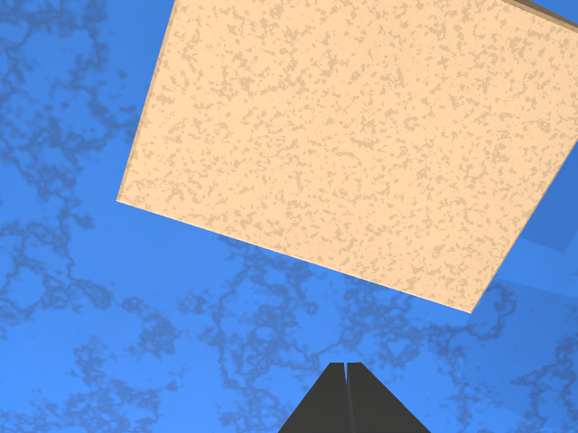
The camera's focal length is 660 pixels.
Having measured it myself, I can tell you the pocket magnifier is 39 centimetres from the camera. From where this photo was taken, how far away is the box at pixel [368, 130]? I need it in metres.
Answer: 0.126
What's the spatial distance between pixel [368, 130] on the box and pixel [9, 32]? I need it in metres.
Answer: 0.134
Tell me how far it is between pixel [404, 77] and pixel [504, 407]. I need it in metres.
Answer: 0.204
